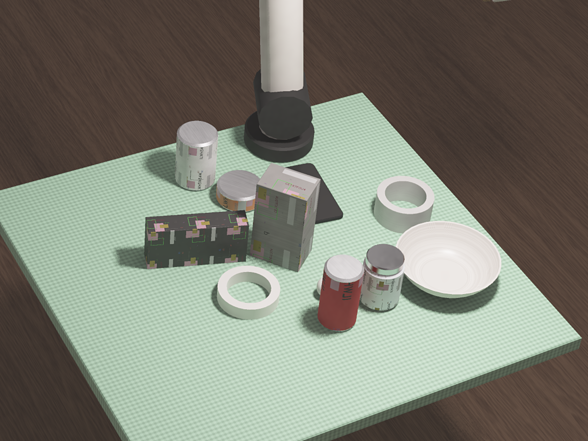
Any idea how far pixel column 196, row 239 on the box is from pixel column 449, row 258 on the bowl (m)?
0.45 m
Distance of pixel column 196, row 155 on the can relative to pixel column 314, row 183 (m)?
0.26 m
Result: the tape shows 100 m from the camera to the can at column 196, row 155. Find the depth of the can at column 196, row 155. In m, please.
Roughly 2.88 m. The 100 m figure must have the wrong number or unit.
